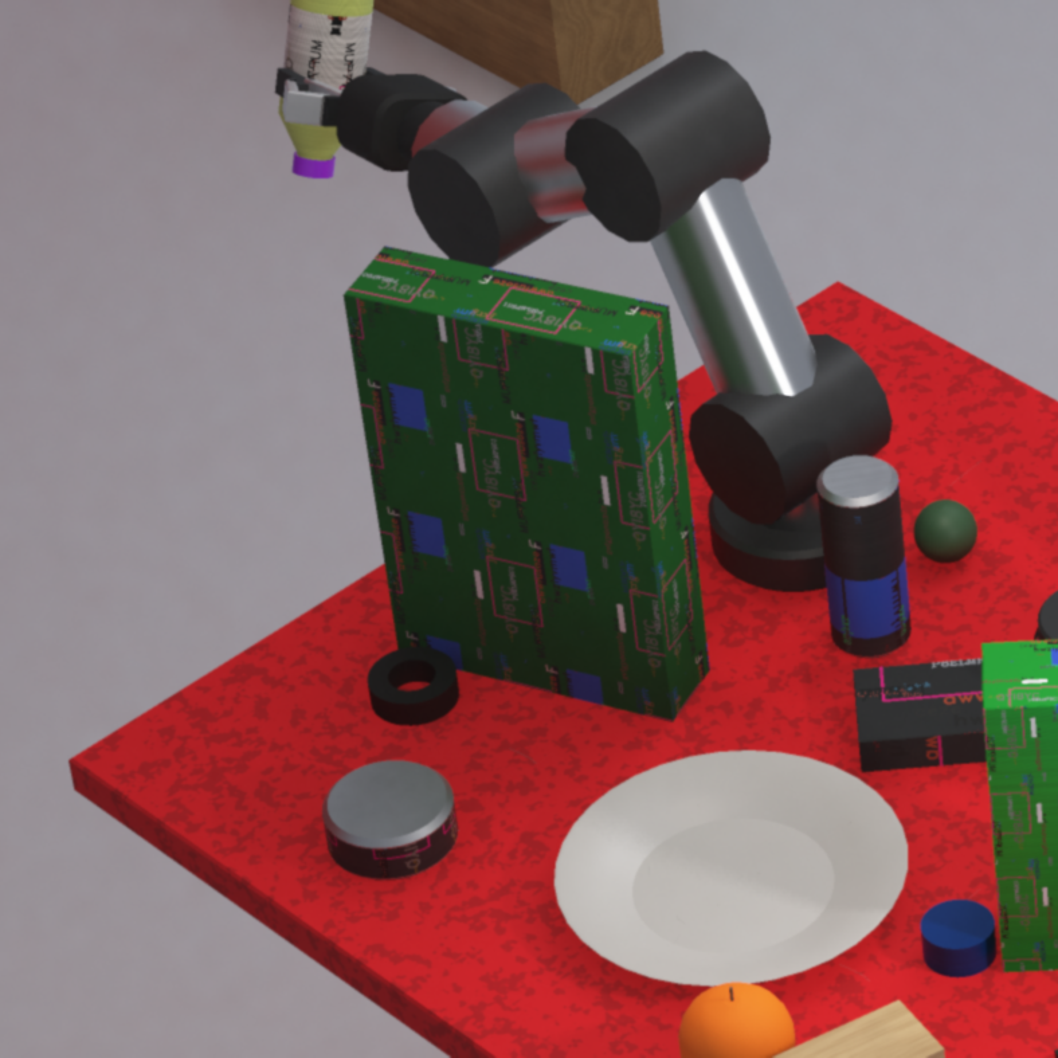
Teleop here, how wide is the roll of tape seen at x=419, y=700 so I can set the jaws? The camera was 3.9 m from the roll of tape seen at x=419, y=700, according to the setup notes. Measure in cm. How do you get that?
Depth ≈ 390.0 cm (given)
Edges: (368, 686), (458, 686)
Apparent span = 458 − 368 = 90 px
Focal length ≈ 5920 px
Real span = depth × apparent span ÷ focal length = 390.0 × 90 ÷ 5920 = 5.9 cm
